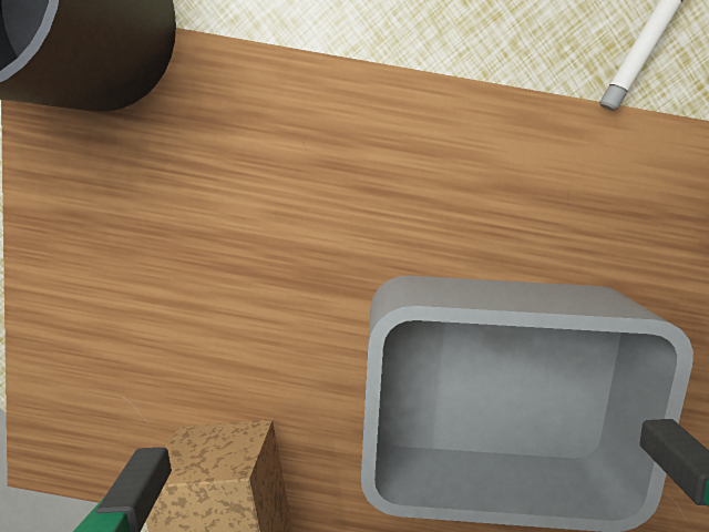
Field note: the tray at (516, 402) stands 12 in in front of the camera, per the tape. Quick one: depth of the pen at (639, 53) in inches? 9.7 in
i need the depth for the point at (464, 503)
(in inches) 10.5 in
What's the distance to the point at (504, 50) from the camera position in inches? 10.2 in
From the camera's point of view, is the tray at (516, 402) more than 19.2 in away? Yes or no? No
